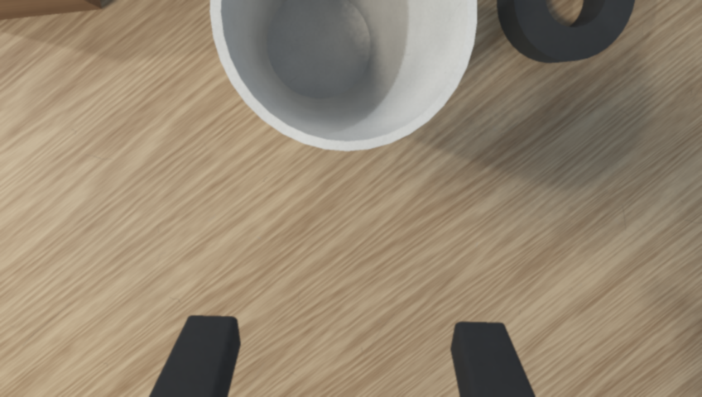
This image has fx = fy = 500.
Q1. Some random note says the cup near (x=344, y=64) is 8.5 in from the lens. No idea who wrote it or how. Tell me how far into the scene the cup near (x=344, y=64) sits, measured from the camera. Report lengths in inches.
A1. 9.7 in

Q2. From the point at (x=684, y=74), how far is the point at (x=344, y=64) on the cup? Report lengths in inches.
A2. 7.6 in

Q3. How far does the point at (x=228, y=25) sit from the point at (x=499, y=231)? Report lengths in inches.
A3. 7.5 in

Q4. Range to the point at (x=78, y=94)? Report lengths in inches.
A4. 9.3 in

